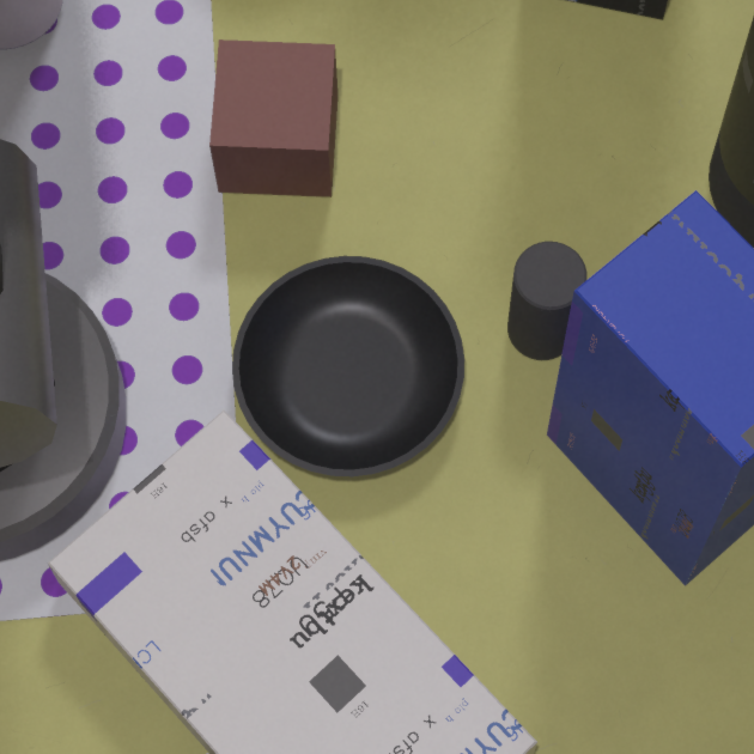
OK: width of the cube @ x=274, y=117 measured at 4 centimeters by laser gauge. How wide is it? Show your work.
Real span = 4.0 cm (as stated)
So the width is 4.0 cm.
